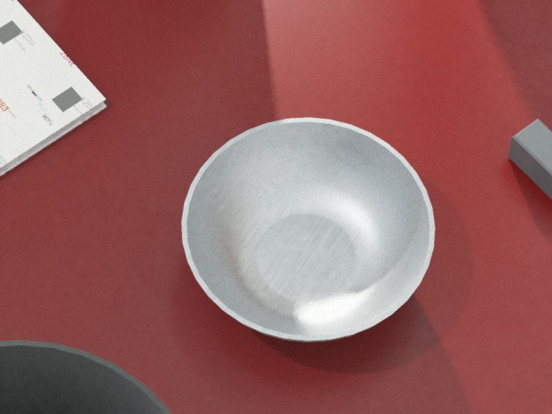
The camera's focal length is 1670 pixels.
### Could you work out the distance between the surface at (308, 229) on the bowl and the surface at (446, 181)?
95 millimeters

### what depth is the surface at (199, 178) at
999 millimeters

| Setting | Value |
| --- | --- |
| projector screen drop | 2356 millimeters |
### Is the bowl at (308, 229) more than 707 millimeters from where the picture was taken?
yes

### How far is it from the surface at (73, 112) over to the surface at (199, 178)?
113 millimeters

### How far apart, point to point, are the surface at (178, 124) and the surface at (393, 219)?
156 millimeters

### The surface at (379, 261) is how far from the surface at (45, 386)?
226 millimeters

